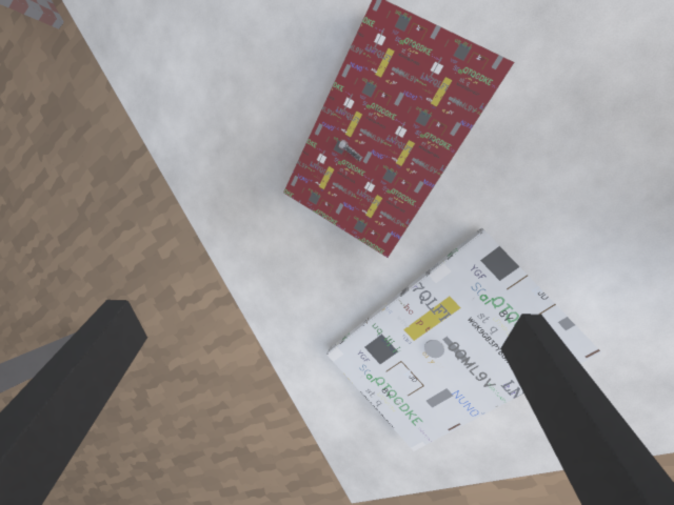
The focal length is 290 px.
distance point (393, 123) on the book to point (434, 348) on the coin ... 217mm.
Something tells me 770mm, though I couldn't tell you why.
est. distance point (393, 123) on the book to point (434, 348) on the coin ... 217mm.
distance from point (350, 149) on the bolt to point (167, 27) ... 263mm.
